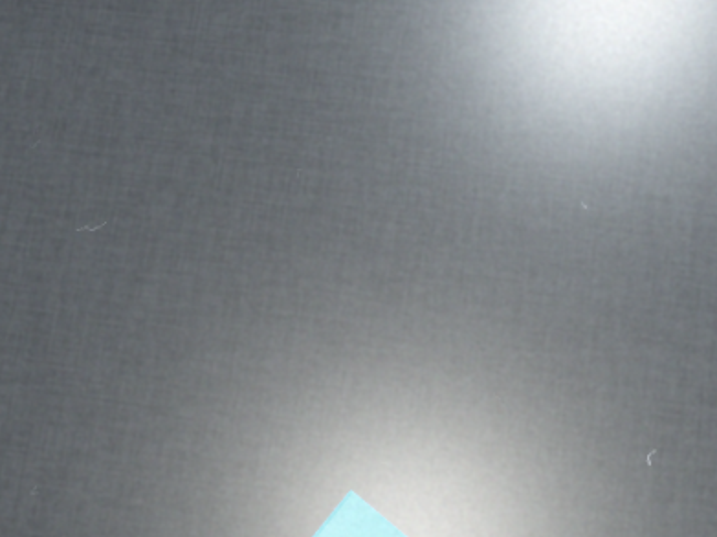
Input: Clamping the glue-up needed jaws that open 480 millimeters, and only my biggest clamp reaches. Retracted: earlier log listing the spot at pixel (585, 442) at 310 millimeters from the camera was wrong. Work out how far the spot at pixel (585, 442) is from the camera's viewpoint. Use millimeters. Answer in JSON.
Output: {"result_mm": 342}
